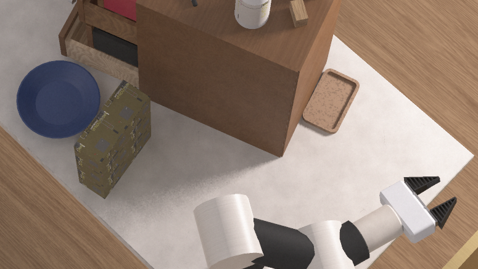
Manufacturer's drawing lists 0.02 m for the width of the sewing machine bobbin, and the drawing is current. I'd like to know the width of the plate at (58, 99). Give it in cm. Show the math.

Depth ≈ 306.4 cm
Endpoints: (16, 99), (100, 99)
Size in pixels = 100 - 16 = 84 px
Focal length ≈ 1550 px
Real size = depth · size in pixels / focal length = 306.4 · 84 / 1550 = 16.6 cm
